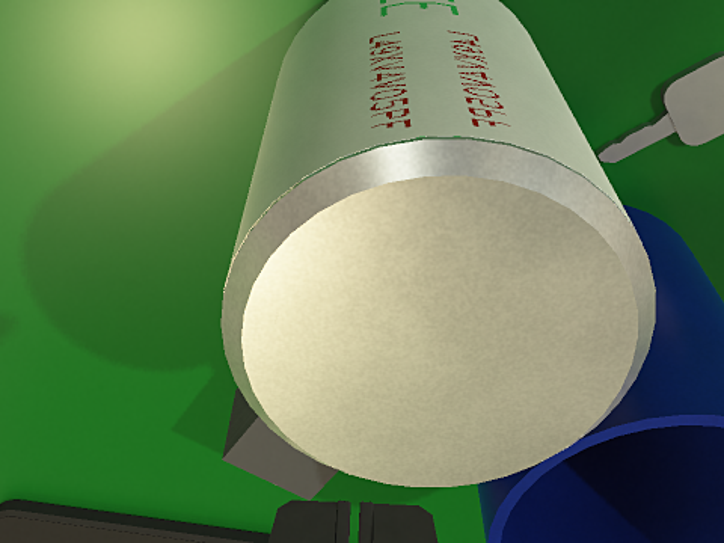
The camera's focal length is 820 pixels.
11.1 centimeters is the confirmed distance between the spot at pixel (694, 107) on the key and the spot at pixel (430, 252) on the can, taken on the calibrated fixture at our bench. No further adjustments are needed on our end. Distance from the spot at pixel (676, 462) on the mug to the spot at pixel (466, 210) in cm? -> About 13.3 cm.
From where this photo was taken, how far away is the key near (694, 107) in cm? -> About 18.7 cm.
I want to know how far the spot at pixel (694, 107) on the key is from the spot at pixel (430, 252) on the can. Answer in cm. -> 11.1 cm.
